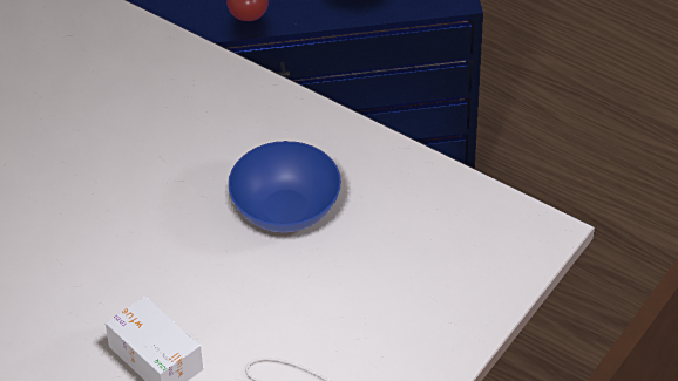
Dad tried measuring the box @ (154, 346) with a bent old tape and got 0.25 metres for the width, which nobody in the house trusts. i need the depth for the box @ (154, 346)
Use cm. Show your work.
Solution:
Physical span ~ 8.9 cm
Opposite edges: (132, 369), (175, 323)
Span in the image = sqrt((175 - 132)**2 + (369 - 323)**2) = 63 px
Focal length ~ 1980 px
Depth = focal length * physical span / span in the image = 1980 * 8.9 / 63 = 279.7 cm
